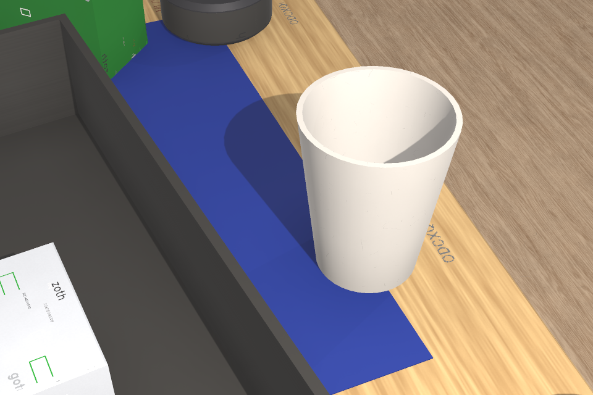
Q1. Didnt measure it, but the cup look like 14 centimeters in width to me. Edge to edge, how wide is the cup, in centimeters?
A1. about 7.1 centimeters

